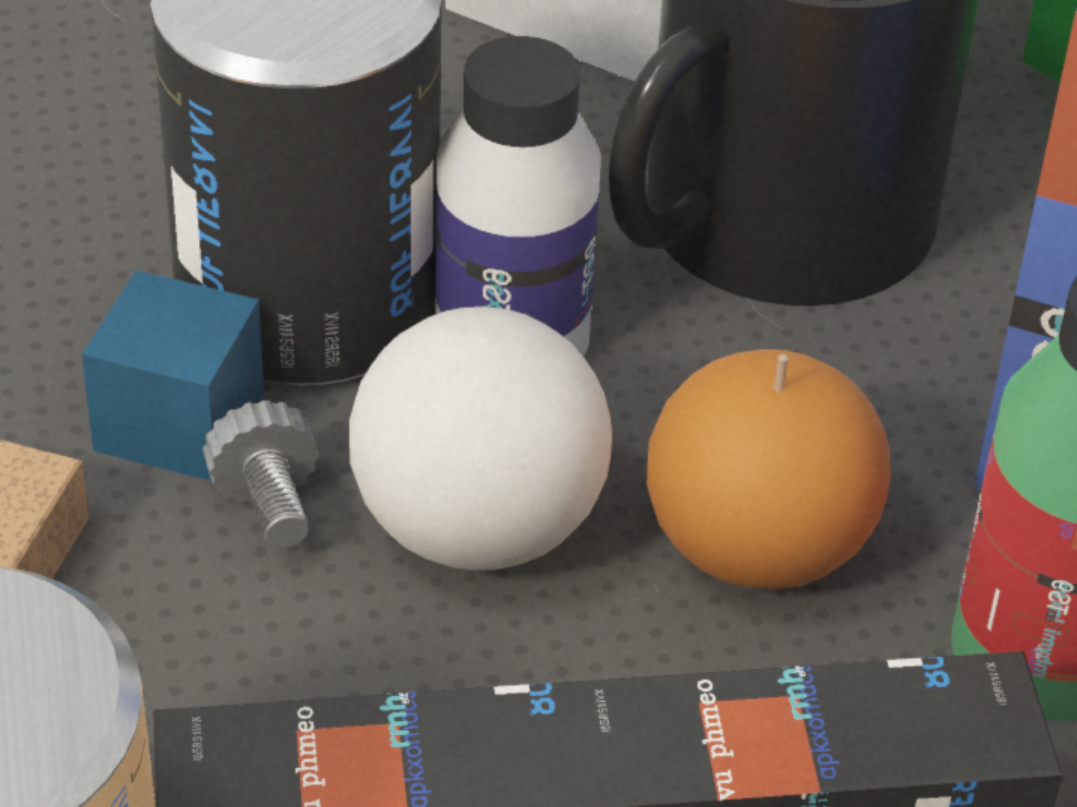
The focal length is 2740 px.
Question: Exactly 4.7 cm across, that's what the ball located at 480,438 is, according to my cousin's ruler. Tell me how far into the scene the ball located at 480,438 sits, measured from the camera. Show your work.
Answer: Real size ≈ 4.7 cm (your figure)
Endpoints: (350, 438), (611, 438)
Apparent size = 611 - 350 = 261 px
Depth = focal length · real size / apparent size = 2740 · 4.7 / 261 = 49.3 cm
